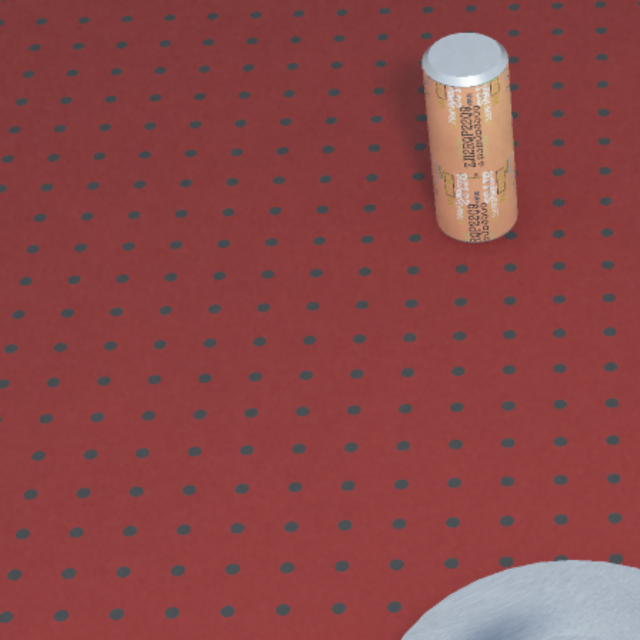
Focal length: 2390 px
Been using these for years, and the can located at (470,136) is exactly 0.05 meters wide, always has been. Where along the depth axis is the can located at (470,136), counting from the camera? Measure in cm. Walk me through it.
Actual size = 5.0 cm (your figure)
Opposite edges: (428, 140), (511, 134)
Size in pixels = √((511 − 428)² + (140 − 134)²) = 83 px
Depth = focal length × actual size / size in pixels = 2390 × 5.0 / 83 = 144.0 cm
